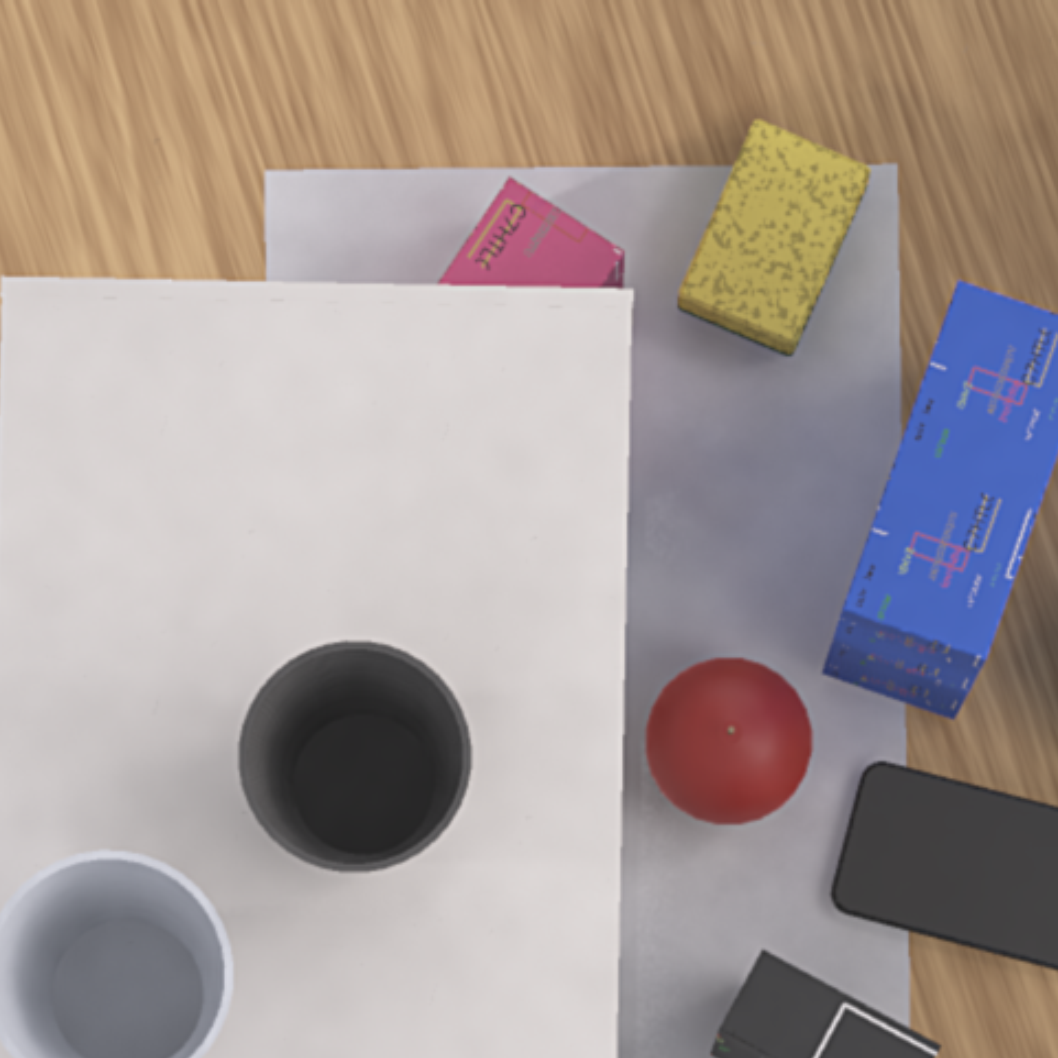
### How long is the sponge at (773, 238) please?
roughly 0.09 m

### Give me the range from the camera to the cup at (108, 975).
roughly 2.28 m

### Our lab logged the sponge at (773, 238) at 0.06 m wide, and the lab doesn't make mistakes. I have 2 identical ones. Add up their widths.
0.12 m

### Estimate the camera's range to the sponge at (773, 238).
roughly 2.84 m

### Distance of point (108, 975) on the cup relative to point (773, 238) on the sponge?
roughly 0.66 m

